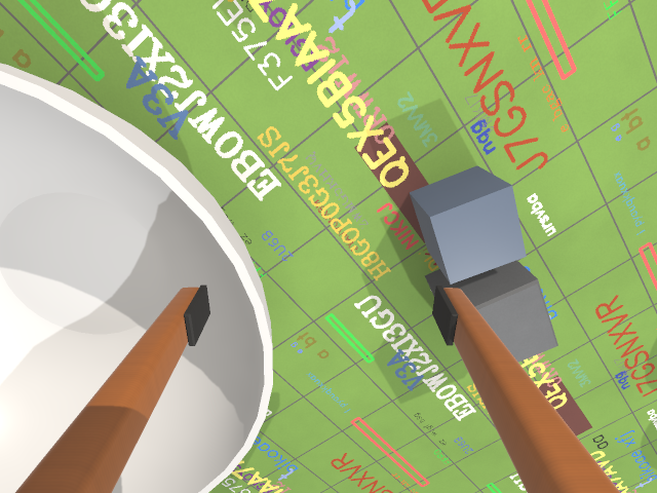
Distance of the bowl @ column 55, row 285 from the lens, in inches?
7.4
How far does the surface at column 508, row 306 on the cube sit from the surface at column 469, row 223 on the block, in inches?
1.6
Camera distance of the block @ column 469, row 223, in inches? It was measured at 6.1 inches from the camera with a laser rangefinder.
6.1
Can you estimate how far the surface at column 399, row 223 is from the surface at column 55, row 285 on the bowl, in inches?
6.7
